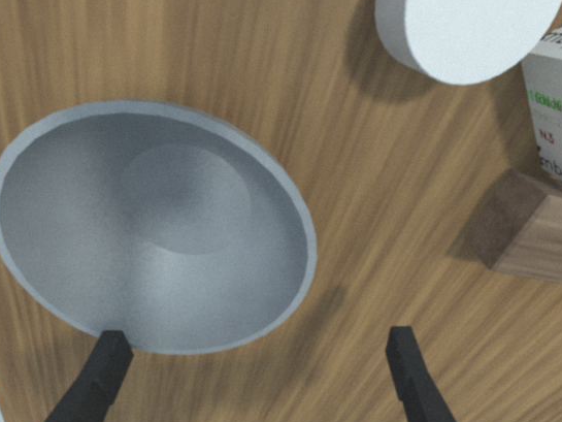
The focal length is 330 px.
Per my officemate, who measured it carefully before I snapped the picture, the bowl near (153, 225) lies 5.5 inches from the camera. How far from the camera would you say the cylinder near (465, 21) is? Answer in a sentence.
The cylinder near (465, 21) has a depth from the camera of 3.2 inches.
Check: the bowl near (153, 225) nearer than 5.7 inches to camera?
yep
